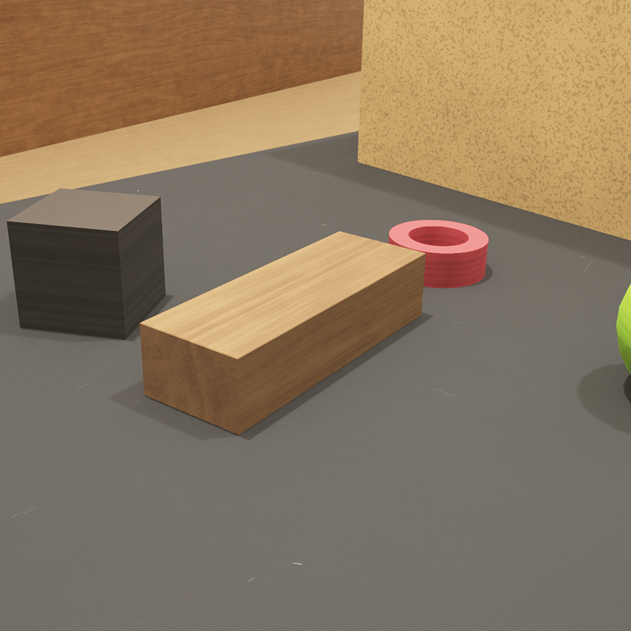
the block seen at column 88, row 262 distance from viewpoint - 39.4 cm
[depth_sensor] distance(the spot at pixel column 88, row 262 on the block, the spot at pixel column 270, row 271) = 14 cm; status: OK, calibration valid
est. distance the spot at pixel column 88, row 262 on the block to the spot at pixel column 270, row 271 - 14 cm
